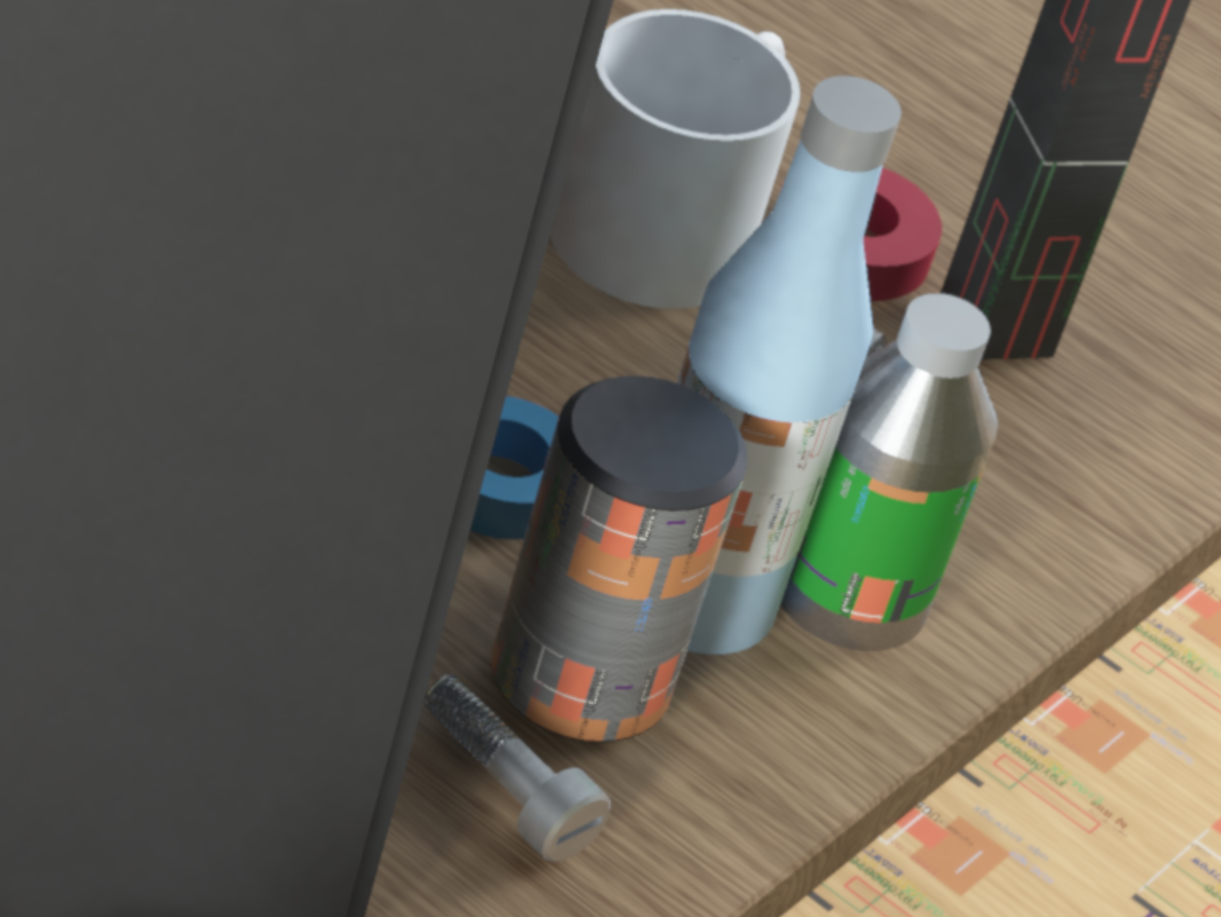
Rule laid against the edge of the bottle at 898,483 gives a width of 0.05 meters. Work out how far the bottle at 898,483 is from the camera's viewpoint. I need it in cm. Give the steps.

Real size ≈ 5.0 cm (as stated)
Endpoints: (833, 449), (971, 497)
Apparent size = √((971 − 833)² + (497 − 449)²) = 146 px
Focal length ≈ 4220 px
Distance = focal length × real size ÷ apparent size = 4220 × 5.0 ÷ 146 = 144.5 cm
